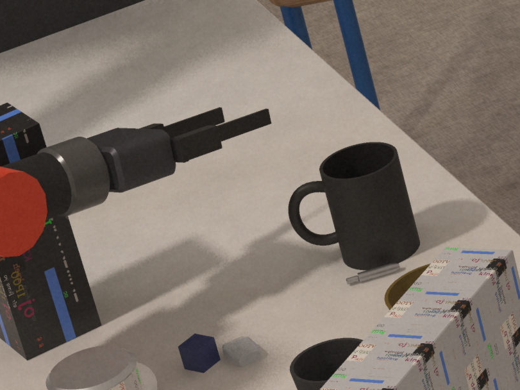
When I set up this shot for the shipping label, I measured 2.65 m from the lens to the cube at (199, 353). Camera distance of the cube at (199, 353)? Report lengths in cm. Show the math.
Depth ≈ 265.0 cm (as stated)
So the depth is 265.0 cm.
